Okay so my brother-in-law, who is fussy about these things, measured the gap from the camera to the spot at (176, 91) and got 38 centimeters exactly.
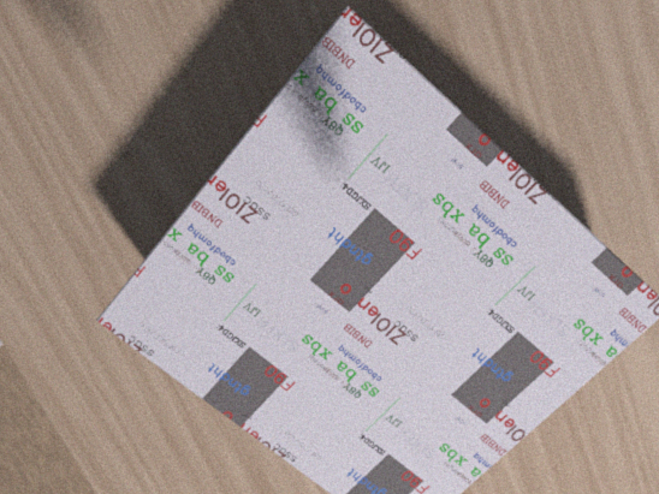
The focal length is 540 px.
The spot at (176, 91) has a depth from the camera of 38 centimeters.
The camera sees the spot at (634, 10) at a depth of 35 centimeters.
